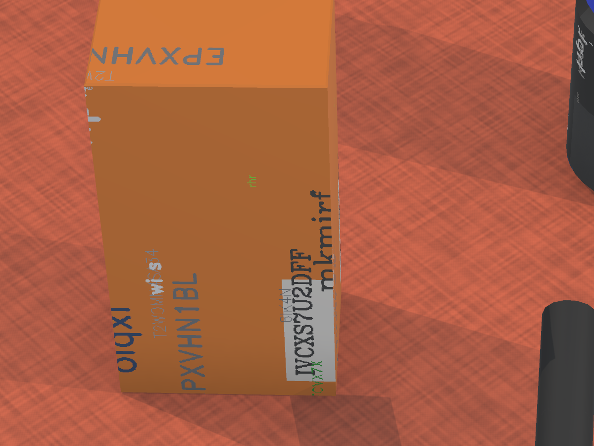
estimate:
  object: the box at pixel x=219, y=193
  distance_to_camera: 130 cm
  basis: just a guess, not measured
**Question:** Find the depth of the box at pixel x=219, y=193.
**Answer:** Its depth is about 92.2 cm.

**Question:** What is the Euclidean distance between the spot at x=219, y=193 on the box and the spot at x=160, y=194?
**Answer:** Roughly 2.3 cm.

